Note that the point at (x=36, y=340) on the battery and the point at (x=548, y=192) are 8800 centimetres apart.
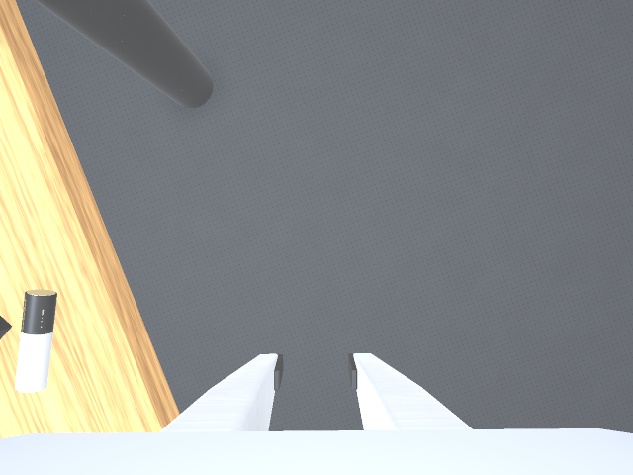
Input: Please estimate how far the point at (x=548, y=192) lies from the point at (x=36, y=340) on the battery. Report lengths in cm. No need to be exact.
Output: That 8800 centimetres doesn't fit this picture. I'd estimate 93 centimetres.
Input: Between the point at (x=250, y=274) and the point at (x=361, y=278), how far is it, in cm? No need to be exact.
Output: 23 centimetres
